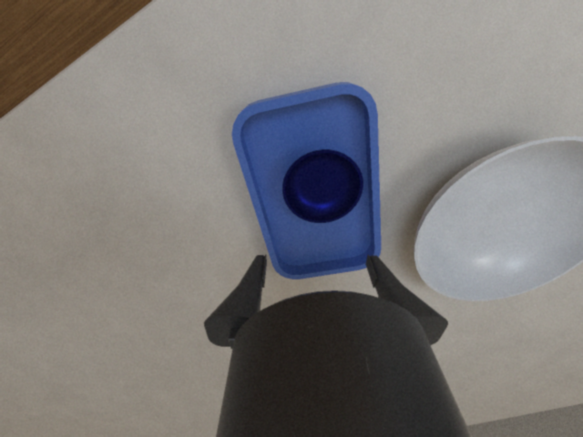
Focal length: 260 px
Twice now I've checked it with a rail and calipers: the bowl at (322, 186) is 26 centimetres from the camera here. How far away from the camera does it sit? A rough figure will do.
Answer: 26 centimetres
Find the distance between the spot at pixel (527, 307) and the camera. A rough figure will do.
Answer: ~37 centimetres
